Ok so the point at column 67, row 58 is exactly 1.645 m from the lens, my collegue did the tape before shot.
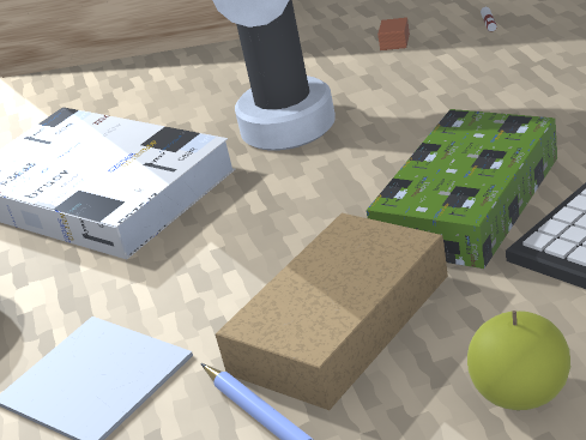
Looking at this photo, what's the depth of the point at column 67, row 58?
1.645 m

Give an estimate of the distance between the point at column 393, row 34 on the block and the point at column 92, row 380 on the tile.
~0.693 m

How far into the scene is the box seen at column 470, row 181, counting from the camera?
~1.078 m

